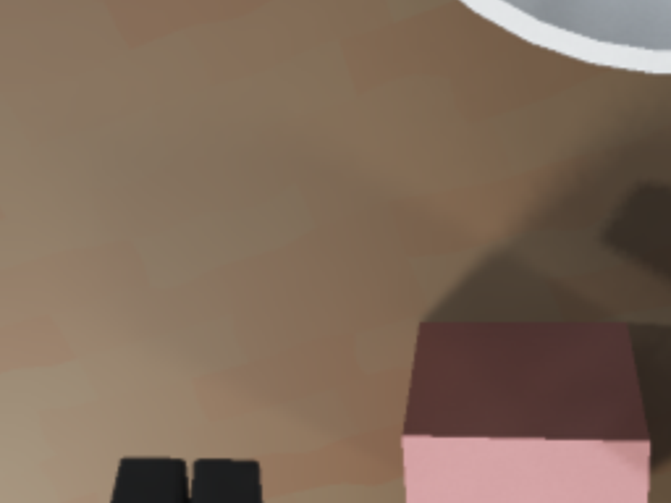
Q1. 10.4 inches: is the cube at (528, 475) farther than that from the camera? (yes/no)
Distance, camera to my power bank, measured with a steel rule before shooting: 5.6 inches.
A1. No.

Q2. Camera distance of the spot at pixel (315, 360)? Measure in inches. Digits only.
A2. 8.3

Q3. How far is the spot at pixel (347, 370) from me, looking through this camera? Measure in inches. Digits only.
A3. 8.3

